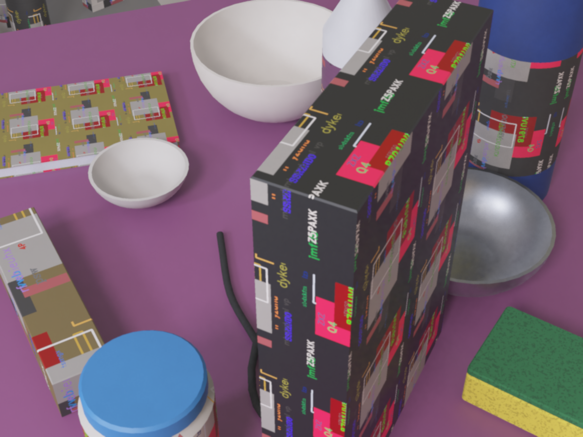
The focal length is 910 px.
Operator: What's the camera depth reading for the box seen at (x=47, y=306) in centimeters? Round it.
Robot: 67
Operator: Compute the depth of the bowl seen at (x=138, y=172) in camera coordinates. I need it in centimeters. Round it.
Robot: 84
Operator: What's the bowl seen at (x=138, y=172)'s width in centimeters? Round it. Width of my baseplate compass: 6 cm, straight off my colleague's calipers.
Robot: 9
